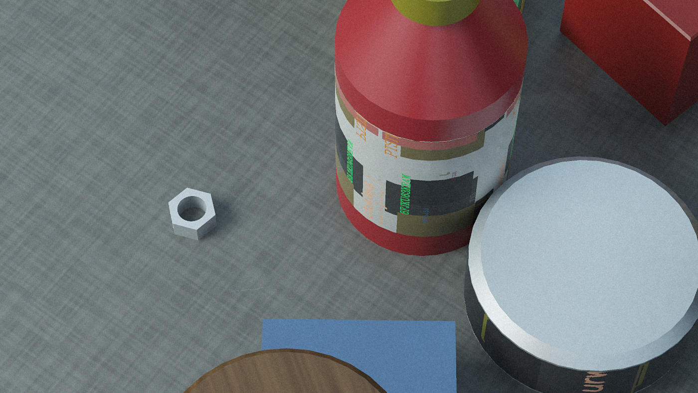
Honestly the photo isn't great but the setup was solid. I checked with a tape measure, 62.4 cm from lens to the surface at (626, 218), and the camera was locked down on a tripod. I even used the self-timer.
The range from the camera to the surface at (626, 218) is 62.4 cm.
